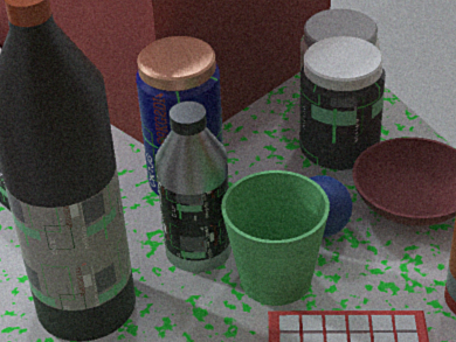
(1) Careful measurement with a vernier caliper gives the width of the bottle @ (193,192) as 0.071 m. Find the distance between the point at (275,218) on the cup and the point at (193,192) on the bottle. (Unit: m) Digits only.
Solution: 0.108
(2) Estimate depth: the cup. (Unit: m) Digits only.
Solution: 1.025
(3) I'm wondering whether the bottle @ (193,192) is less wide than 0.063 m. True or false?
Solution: false
